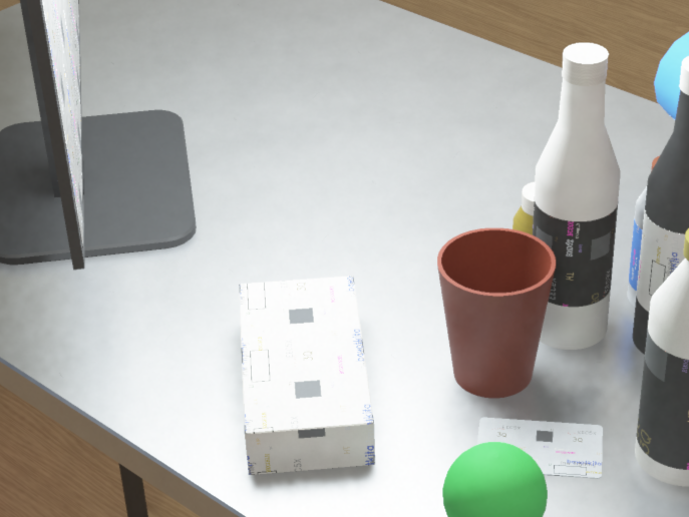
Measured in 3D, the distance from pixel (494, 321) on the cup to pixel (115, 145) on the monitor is 48 cm.
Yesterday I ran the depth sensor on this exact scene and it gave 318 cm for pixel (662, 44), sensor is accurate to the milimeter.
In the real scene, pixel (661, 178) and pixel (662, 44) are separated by 224 cm, point to point.
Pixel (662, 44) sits 318 cm from the camera.
